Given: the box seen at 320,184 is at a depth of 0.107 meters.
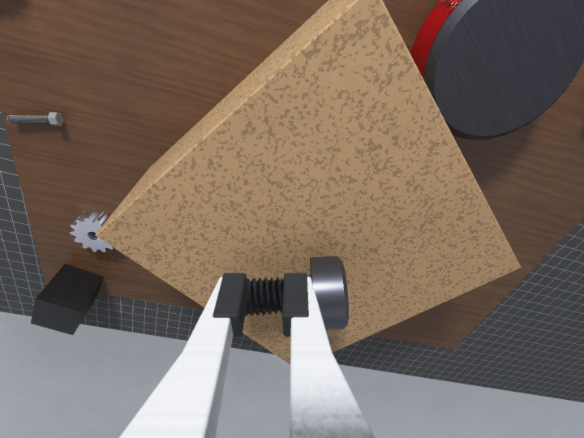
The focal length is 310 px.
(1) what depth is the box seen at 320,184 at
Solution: 0.107 meters
